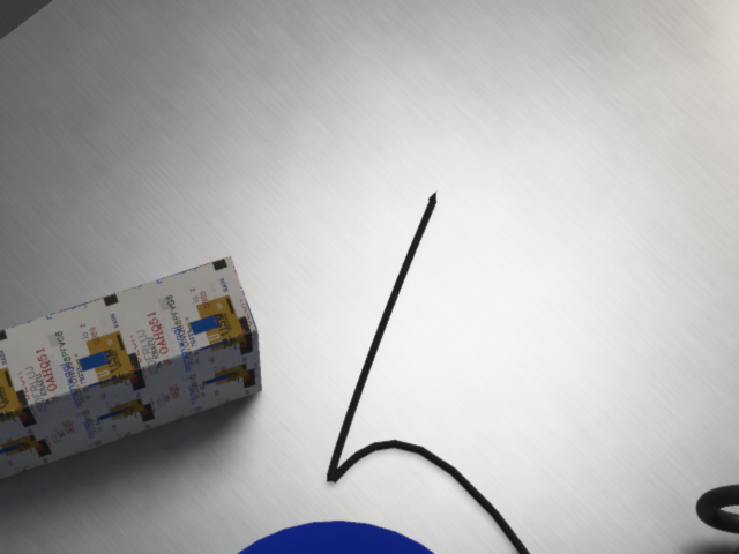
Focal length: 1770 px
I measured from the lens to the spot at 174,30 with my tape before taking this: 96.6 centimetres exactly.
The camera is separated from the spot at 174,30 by 96.6 centimetres.
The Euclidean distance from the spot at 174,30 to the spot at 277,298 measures 16.6 centimetres.
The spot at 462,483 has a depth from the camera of 87.8 centimetres.
